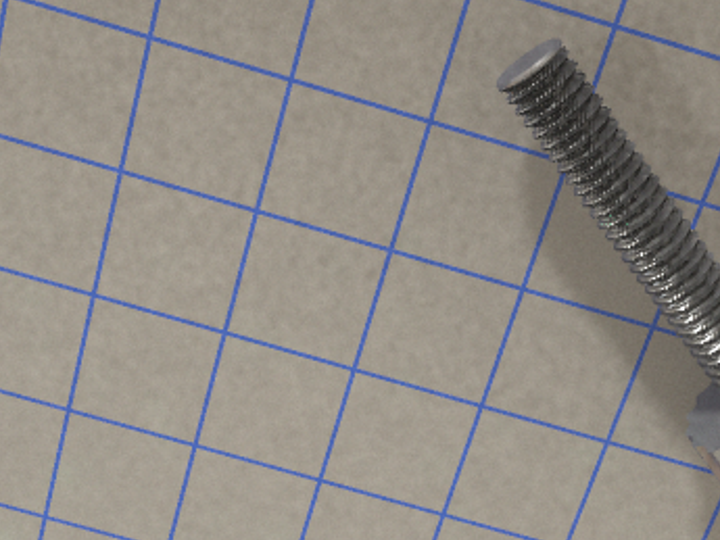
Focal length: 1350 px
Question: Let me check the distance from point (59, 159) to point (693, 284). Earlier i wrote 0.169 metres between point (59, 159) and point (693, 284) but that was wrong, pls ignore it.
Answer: The distance is about 0.139 metres.

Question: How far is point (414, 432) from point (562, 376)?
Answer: Around 0.037 metres, point to point.

